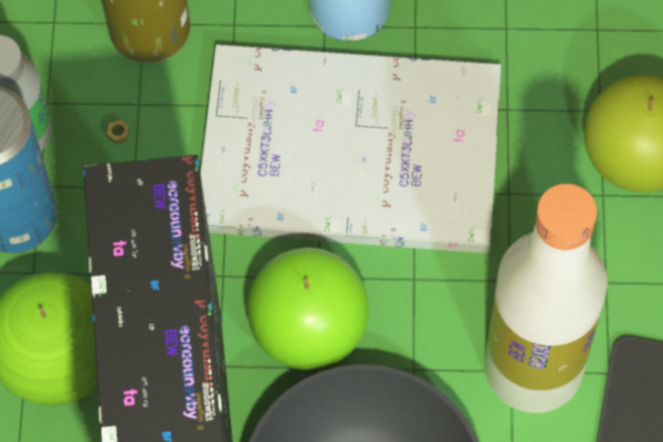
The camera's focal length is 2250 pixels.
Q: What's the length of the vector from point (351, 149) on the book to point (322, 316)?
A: 142 millimetres
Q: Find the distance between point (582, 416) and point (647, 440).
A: 42 millimetres
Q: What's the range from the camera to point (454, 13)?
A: 1463 millimetres
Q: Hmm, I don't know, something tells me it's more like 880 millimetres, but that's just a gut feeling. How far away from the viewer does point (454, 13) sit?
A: 1463 millimetres
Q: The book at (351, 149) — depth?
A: 1409 millimetres
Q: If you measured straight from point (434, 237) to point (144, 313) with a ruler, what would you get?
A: 299 millimetres
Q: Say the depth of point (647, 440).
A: 1337 millimetres
